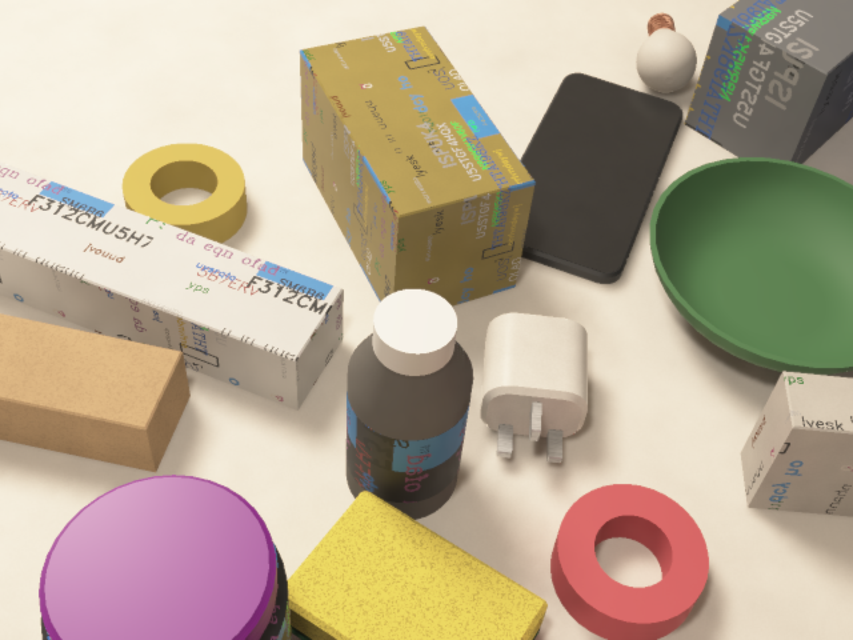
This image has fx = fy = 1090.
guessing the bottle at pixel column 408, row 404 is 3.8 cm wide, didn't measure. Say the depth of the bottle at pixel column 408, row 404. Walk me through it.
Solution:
True span ~ 4.6 cm
Edge pixels: (346, 393), (467, 412)
Span in the image = sqrt((467 - 346)**2 + (412 - 393)**2) = 122 px
Depth = focal length * true span / span in the image = 1090 * 4.6 / 122 = 41.1 cm
